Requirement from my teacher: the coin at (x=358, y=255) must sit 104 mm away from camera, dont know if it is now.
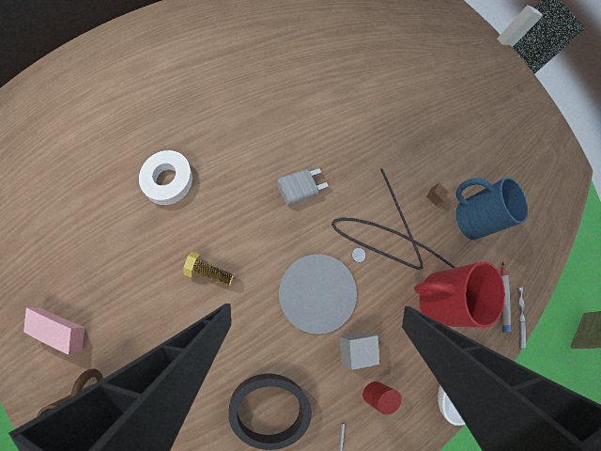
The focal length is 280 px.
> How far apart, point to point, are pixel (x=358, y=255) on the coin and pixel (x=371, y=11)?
629 mm
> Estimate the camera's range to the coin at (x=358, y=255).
357 mm
